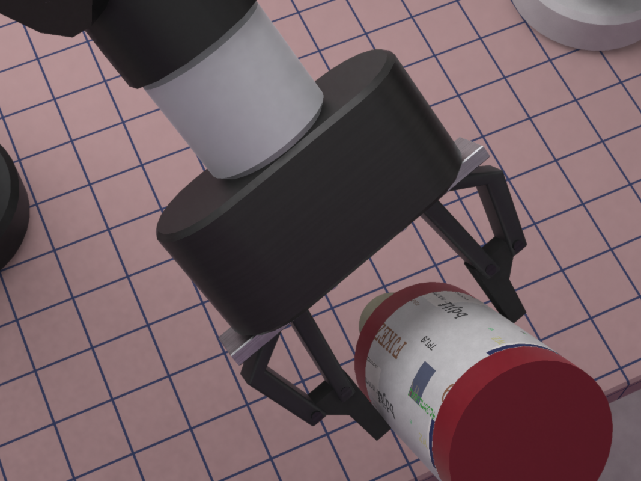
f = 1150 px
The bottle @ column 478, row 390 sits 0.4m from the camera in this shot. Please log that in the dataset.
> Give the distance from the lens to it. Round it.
0.4m.
